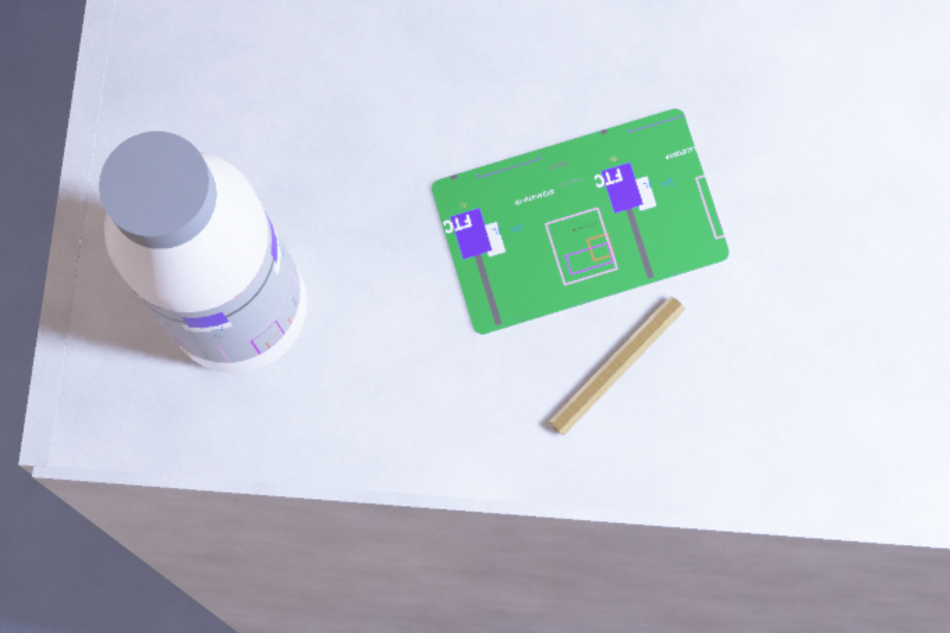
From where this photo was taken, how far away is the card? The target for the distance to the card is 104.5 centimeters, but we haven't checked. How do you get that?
Real size ≈ 8.6 cm
Endpoints: (453, 259), (707, 182)
Apparent size = √((707 - 453)² + (259 - 182)²) = 265 px
Focal length ≈ 2680 px
Depth = focal length × real size / apparent size = 2680 × 8.6 / 265 = 87.0 cm
